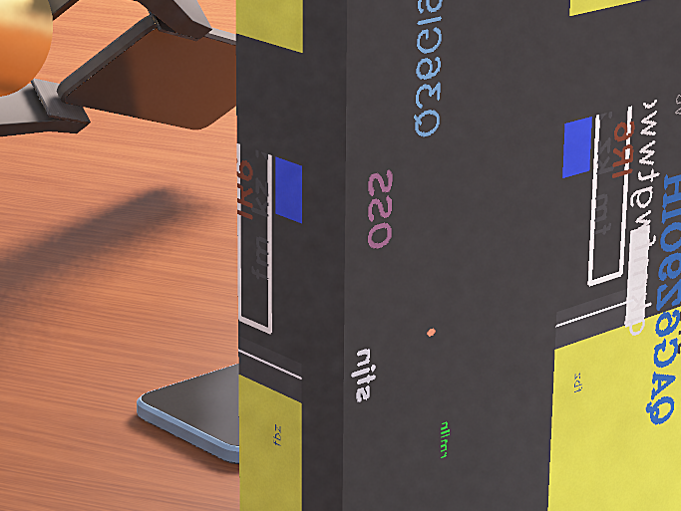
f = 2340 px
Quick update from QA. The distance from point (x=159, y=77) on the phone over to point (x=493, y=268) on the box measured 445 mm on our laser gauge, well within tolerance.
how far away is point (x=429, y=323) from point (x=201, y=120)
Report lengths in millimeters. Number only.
516
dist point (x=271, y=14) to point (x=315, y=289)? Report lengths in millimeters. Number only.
72
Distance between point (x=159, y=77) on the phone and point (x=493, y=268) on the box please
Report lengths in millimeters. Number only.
445
